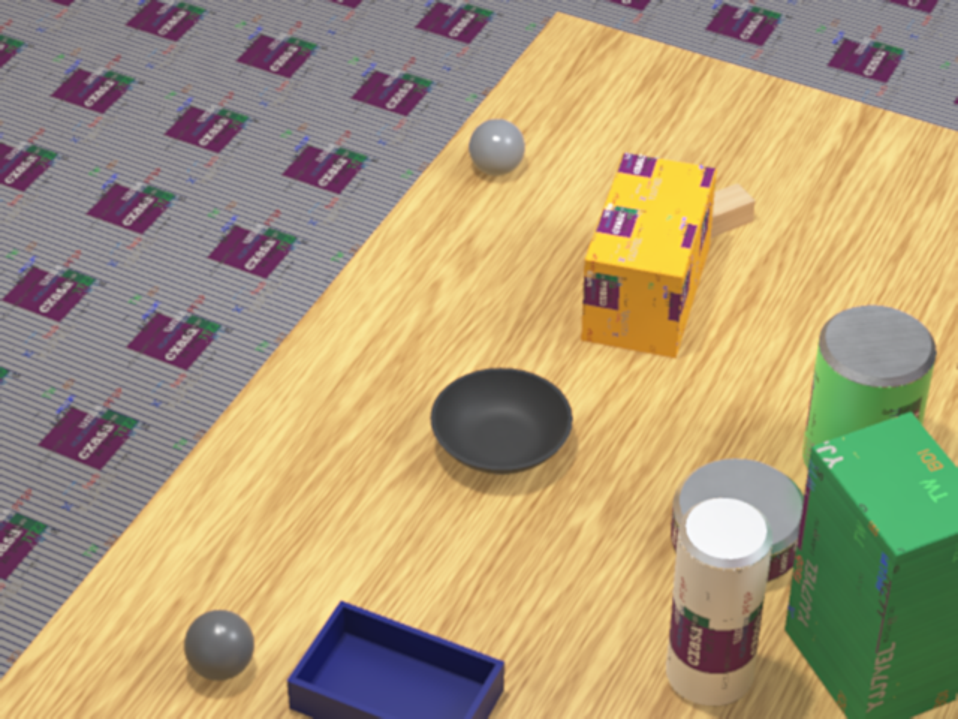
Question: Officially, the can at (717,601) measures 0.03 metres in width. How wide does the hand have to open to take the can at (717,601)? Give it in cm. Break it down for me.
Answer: True span ≈ 3.0 cm, as given
Answer: 3.0 cm
